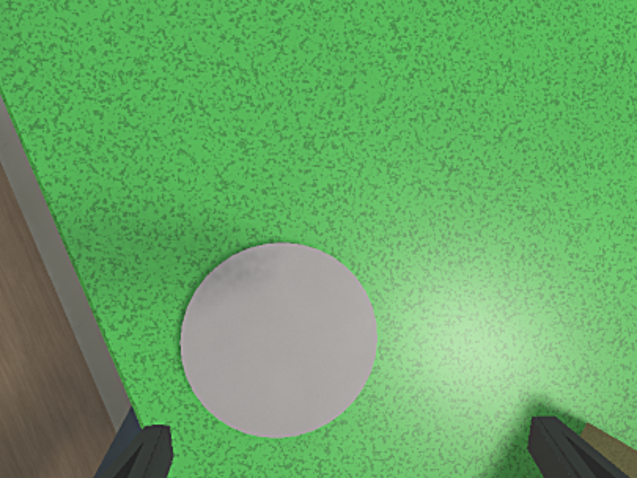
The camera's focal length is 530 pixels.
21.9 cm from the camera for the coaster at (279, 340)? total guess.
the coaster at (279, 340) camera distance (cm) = 23.4
